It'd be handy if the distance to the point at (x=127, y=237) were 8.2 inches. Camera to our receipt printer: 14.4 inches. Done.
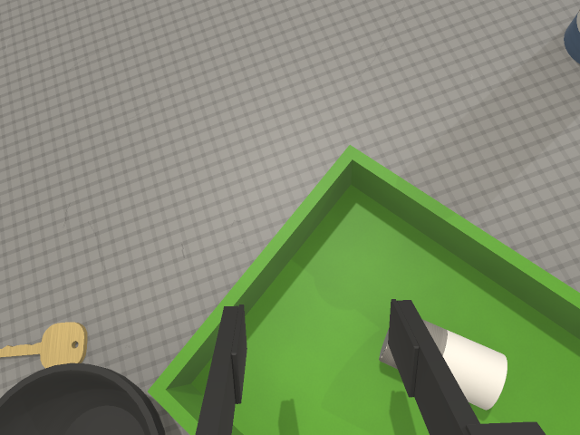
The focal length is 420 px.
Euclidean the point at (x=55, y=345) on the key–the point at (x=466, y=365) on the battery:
8.3 inches
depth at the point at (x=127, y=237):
9.8 inches
